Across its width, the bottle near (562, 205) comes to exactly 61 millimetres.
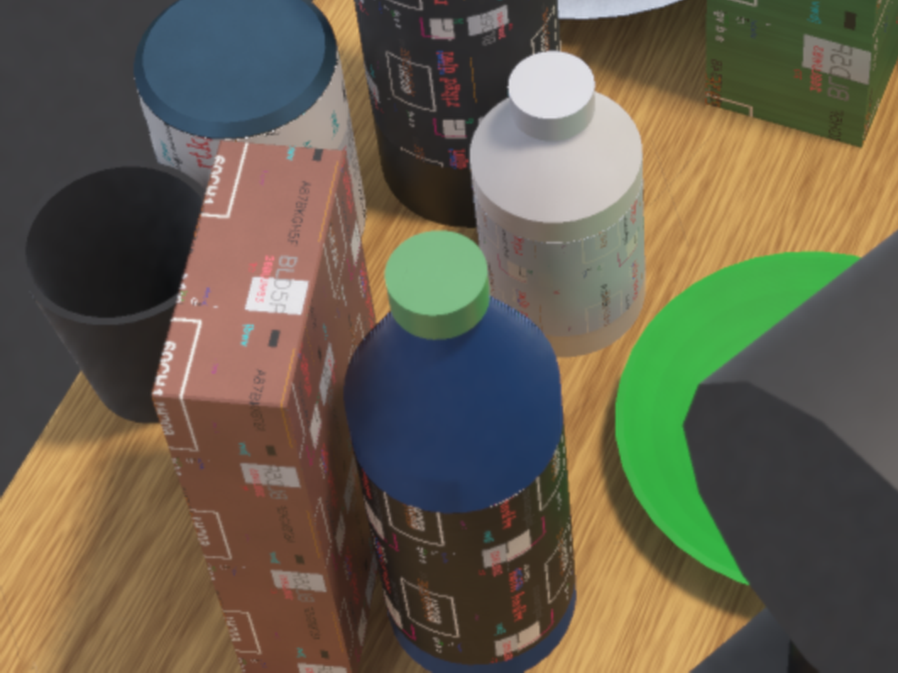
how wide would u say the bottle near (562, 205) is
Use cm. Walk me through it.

True size ≈ 6.1 cm (given)
No estimate is needed, so the answer is 6.1 cm.
